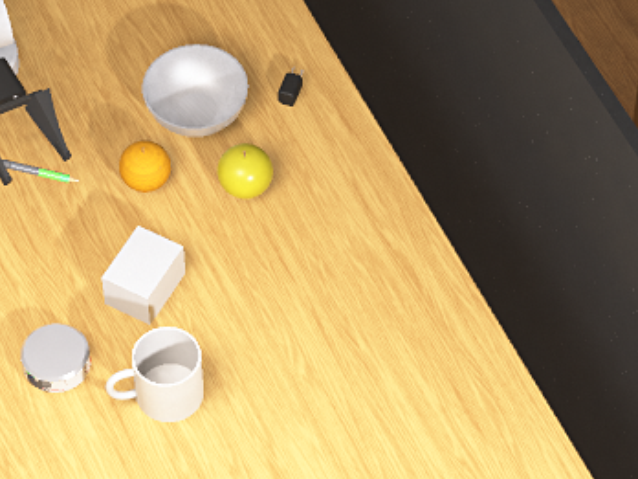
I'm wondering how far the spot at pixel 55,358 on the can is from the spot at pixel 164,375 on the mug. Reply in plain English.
Around 0.14 m, point to point.
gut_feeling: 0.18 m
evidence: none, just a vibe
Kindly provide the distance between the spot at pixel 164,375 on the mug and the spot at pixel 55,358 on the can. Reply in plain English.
The distance is about 0.14 m.
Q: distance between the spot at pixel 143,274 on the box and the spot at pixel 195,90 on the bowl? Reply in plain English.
Roughly 0.34 m in a straight line.
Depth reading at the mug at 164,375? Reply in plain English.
Around 3.46 m.
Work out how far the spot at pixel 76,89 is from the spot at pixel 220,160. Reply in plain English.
Roughly 0.26 m.
